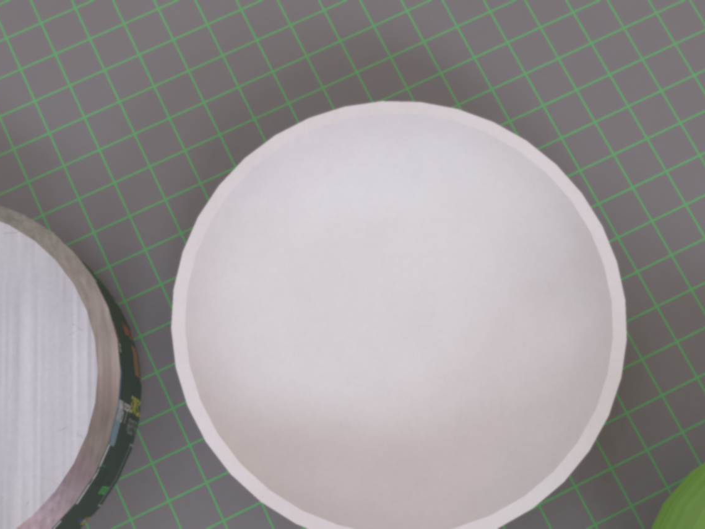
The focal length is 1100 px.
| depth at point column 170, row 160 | 283 mm |
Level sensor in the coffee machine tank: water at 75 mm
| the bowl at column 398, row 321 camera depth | 269 mm |
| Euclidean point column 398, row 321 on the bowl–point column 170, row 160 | 72 mm |
